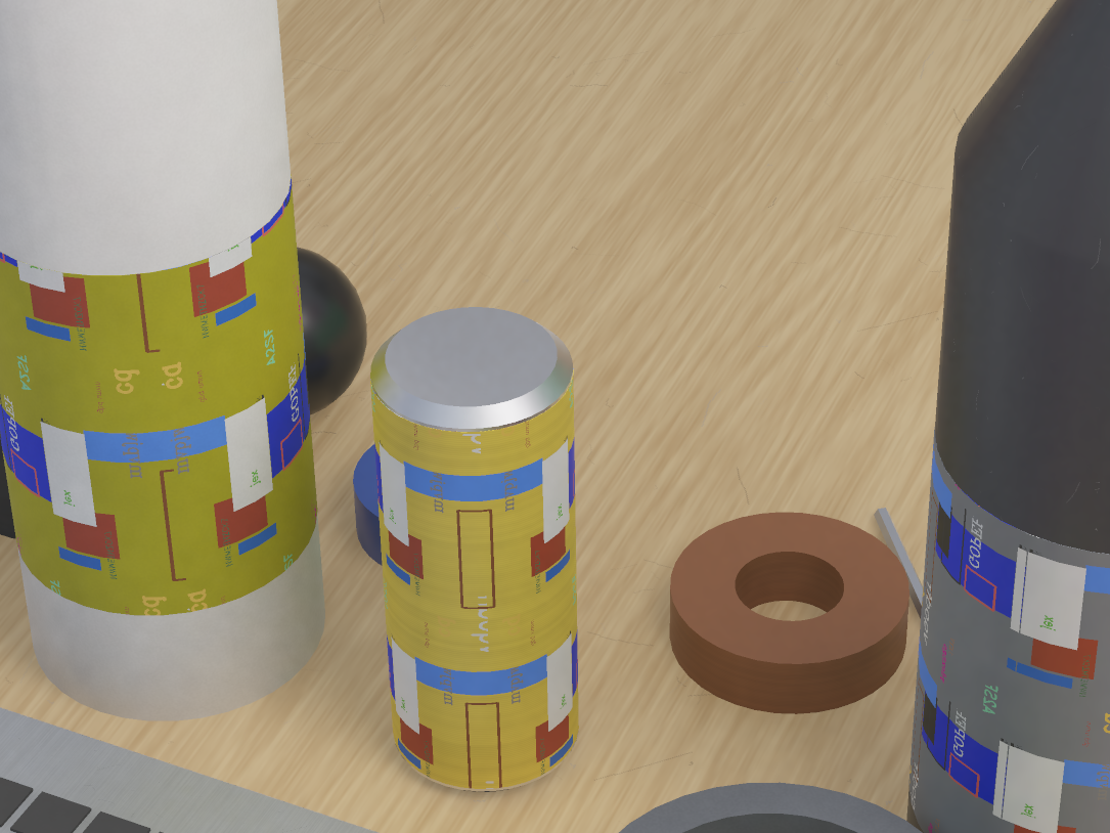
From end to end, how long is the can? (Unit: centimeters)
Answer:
~13.9 cm
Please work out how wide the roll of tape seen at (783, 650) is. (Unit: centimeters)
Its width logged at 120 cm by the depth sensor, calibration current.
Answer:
It looks closer to 6.9 cm, so I'd double-check that 120 cm.
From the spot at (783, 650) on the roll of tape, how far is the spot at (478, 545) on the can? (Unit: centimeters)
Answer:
~11.9 cm
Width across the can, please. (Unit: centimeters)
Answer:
~5.2 cm
